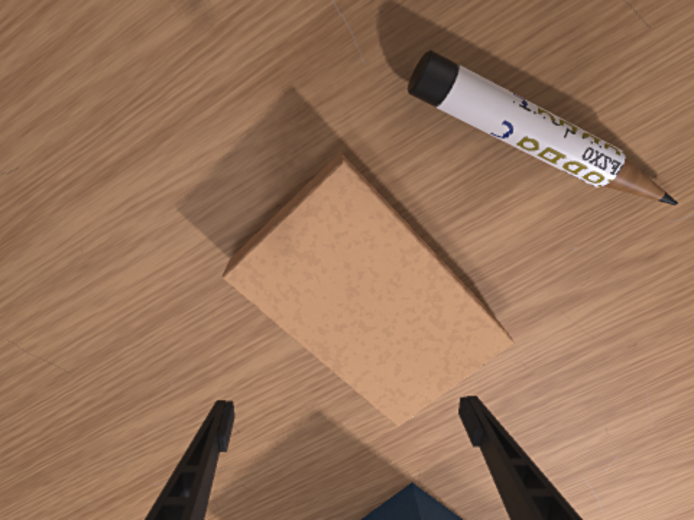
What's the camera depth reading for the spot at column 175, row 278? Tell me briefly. I'd say 21.5 centimeters.
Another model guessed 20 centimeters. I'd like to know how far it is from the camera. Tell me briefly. Close to 21.5 centimeters.
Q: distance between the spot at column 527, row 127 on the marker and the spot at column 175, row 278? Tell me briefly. roughly 17.3 centimeters
